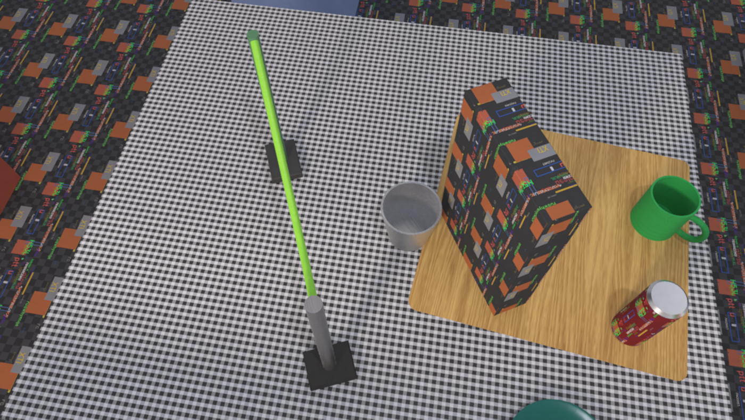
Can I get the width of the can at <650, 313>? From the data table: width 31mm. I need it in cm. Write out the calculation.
Actual size ≈ 3.1 cm (as stated)
There's nothing to calculate: the width is 3.1 cm.
